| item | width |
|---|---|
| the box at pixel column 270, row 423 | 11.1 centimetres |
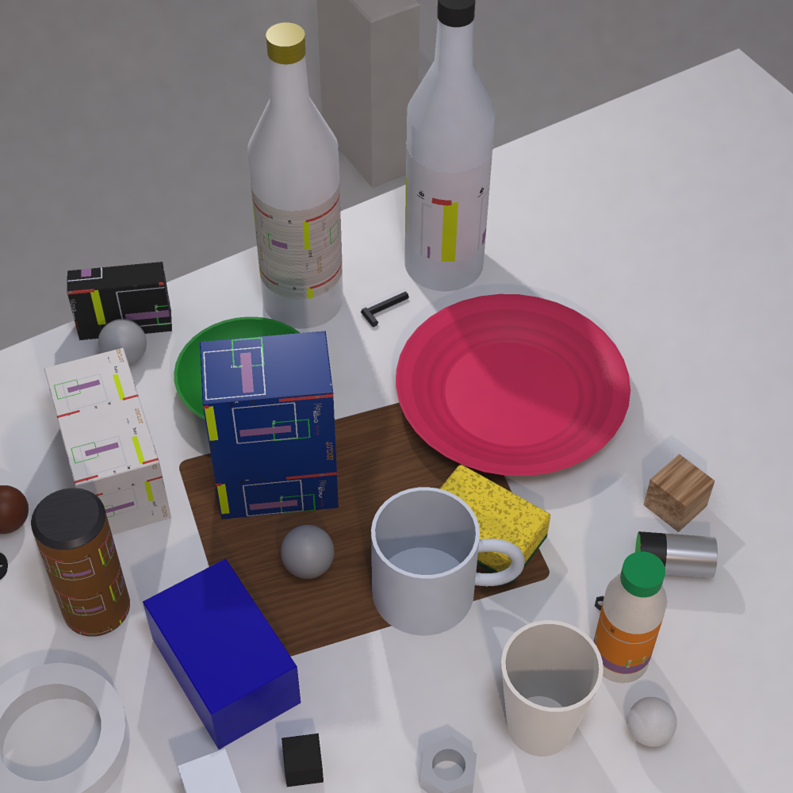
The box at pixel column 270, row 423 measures 11.1 centimetres across.
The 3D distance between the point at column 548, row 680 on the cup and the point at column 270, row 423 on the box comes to 32.7 centimetres.
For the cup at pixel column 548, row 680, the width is 7.6 centimetres.
